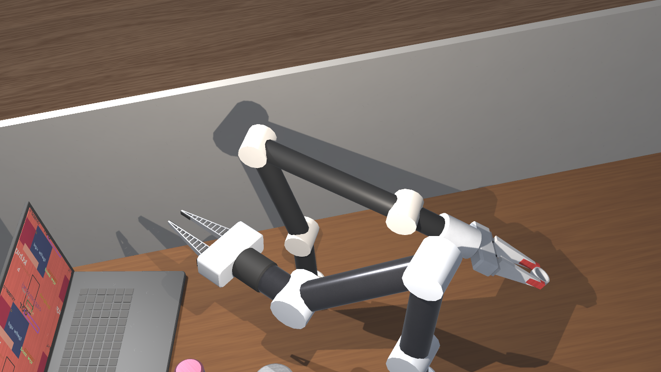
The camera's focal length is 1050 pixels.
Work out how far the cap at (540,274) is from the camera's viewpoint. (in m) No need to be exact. 1.9 m
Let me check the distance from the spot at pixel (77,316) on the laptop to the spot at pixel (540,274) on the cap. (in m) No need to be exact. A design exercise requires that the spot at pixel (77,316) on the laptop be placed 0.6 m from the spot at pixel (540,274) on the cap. 0.9 m
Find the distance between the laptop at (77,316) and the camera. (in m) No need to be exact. 2.1 m
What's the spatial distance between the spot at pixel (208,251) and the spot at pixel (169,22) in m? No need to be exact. 2.1 m
